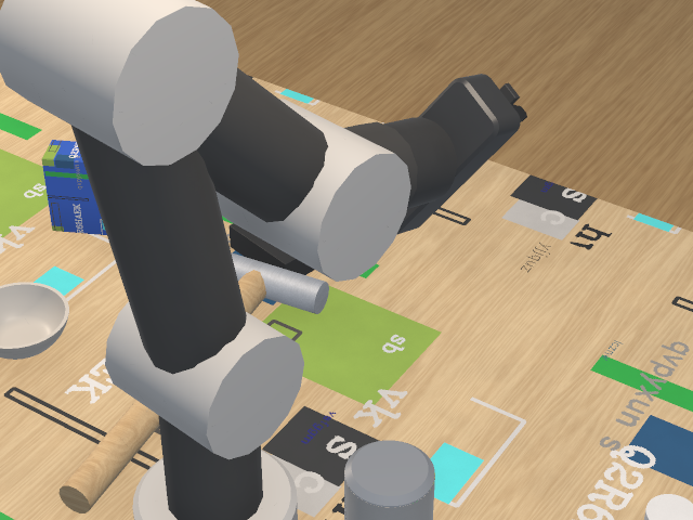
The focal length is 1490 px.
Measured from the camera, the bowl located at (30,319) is 117.5cm away.
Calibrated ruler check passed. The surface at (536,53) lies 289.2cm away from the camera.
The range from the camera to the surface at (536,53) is 289.2cm.
